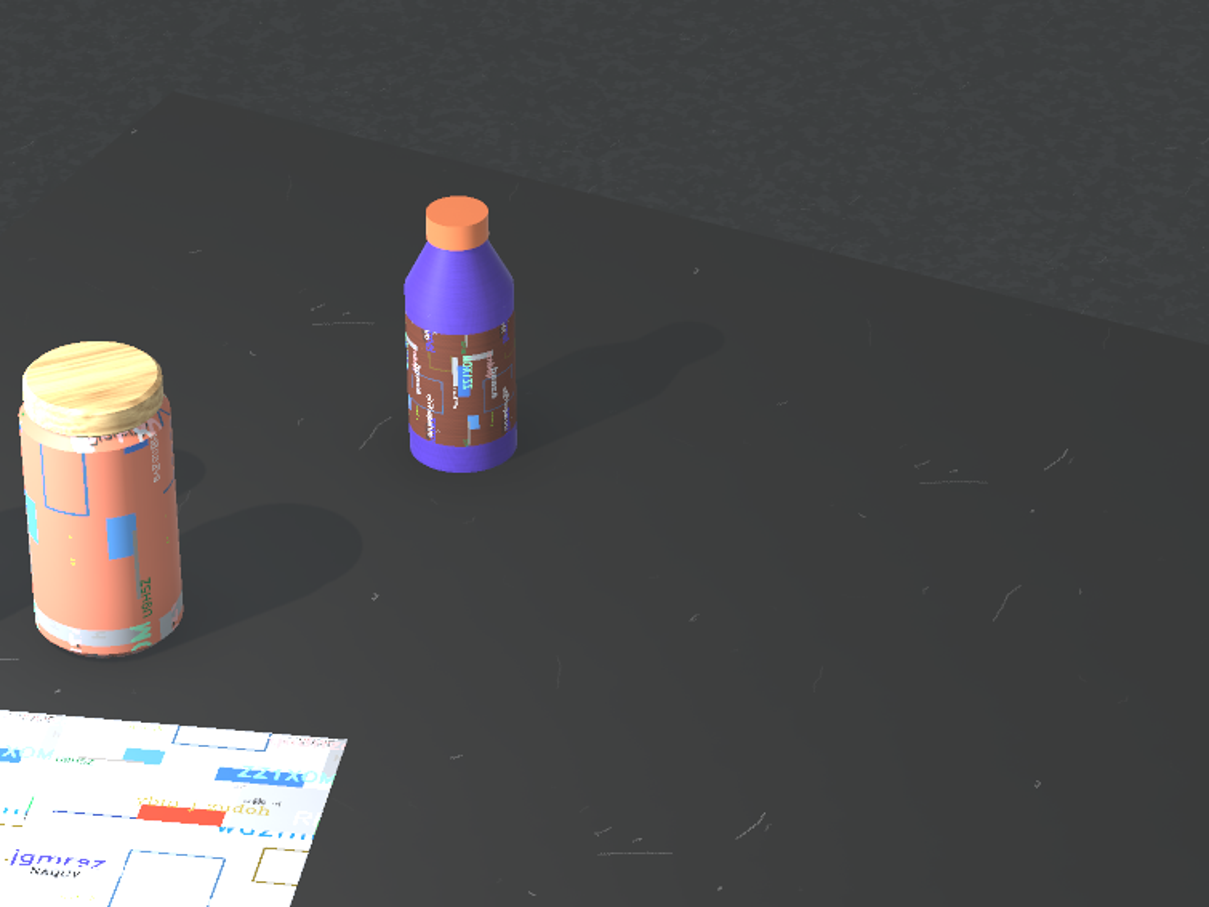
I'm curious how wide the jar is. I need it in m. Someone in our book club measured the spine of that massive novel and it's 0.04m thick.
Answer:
0.07 meters
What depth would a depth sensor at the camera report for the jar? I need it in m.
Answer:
2.48 meters
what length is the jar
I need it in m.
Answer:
0.15 meters
